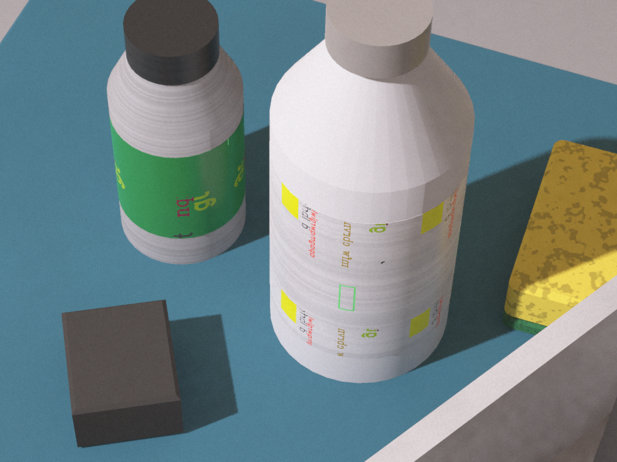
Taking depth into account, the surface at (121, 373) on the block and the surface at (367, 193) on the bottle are 0.109 m apart.
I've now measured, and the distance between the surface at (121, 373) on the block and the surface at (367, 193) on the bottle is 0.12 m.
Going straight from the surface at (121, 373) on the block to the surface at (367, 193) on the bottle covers 0.12 m.
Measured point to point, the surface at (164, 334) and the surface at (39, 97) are 0.15 m apart.
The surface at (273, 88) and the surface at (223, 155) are 0.103 m apart.
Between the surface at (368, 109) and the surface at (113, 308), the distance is 0.14 m.
